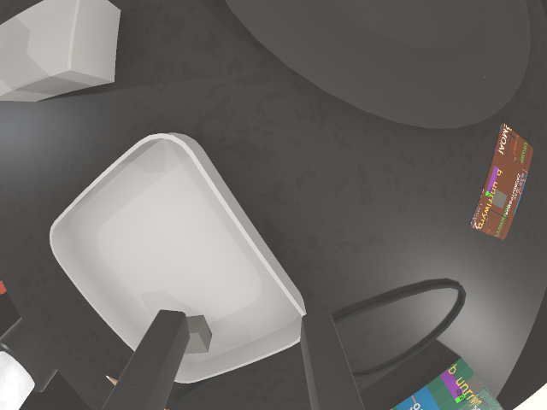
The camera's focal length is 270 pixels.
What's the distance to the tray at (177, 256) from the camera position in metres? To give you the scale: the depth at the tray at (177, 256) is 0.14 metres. 0.14 metres
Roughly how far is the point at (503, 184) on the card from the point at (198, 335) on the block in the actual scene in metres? around 0.222 metres
